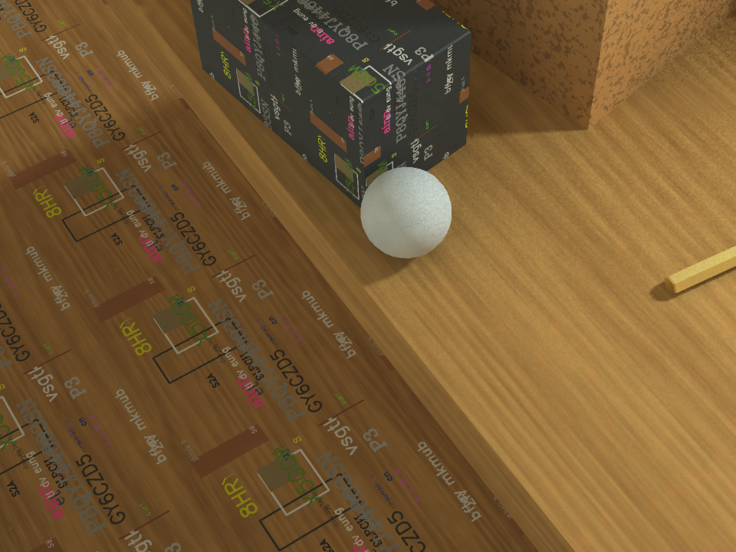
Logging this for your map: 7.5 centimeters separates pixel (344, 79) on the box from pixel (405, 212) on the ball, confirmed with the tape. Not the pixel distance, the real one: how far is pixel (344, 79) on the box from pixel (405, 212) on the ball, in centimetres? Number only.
7.5
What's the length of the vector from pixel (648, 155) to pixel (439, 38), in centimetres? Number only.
15.1
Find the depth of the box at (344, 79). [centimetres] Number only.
67.4
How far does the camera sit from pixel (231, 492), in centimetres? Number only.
168
